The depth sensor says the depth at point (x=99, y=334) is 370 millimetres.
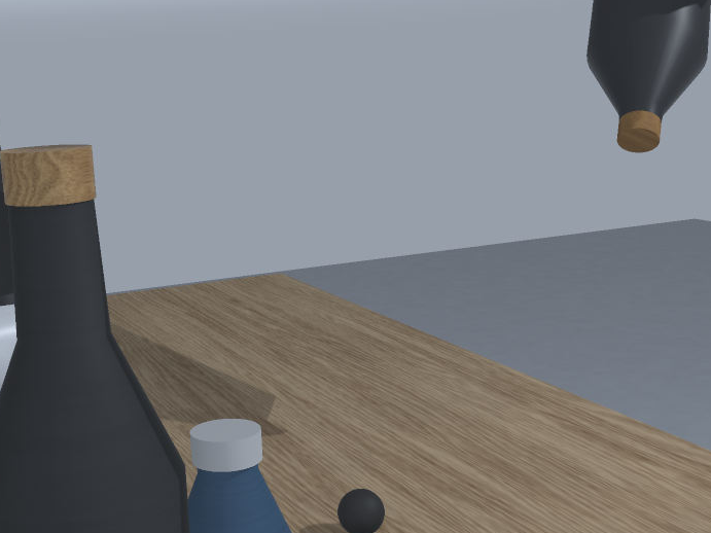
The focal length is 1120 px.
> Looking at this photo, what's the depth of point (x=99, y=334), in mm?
370 millimetres
